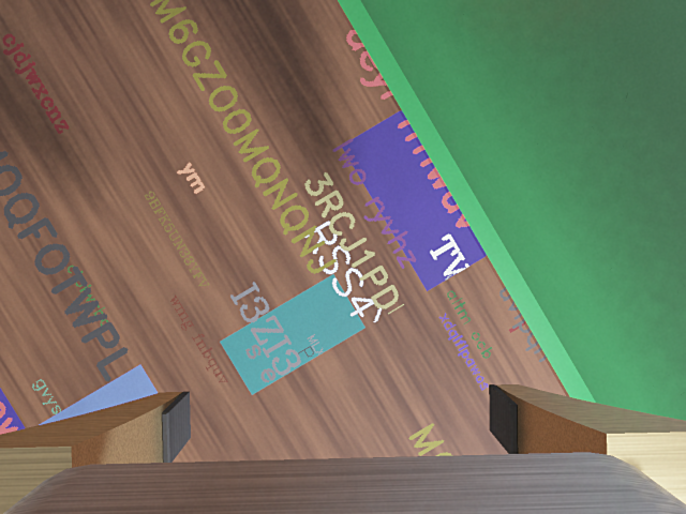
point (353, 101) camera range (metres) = 0.239
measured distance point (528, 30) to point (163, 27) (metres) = 0.438
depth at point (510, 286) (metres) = 1.013
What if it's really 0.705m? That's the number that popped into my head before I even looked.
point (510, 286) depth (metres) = 1.013
